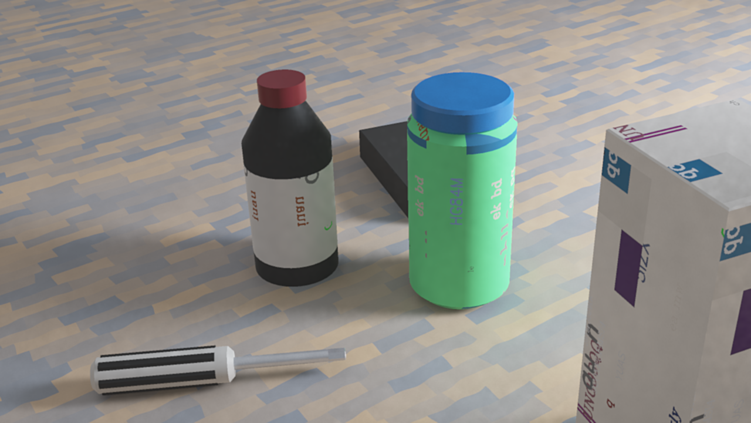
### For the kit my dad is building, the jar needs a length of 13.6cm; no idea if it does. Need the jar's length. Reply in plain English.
That's around 14.5cm.

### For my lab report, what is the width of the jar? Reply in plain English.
Close to 6.3cm.

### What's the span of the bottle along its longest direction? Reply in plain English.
Maybe 14.2cm.

